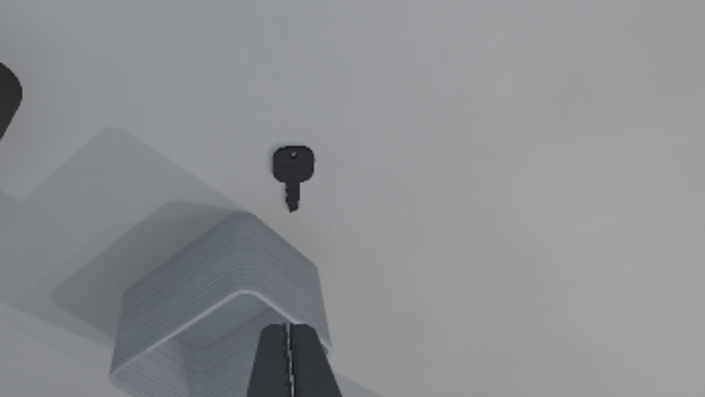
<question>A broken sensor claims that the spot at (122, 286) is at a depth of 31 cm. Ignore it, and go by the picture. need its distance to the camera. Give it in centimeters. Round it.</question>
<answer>39</answer>
